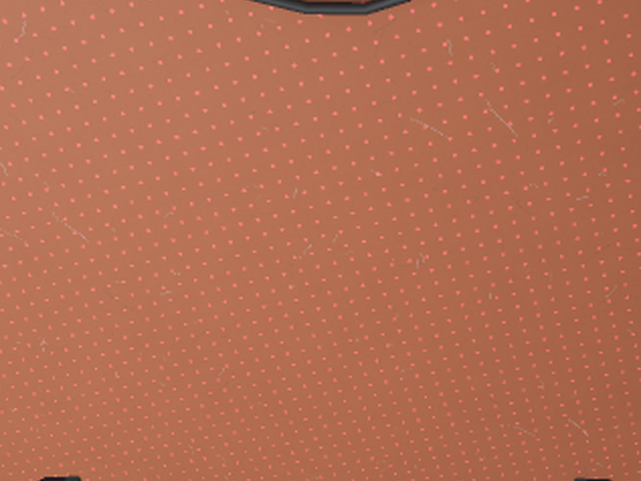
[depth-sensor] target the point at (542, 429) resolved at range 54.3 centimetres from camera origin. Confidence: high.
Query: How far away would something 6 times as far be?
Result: 325.8 centimetres
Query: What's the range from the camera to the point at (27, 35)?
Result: roughly 40.2 centimetres
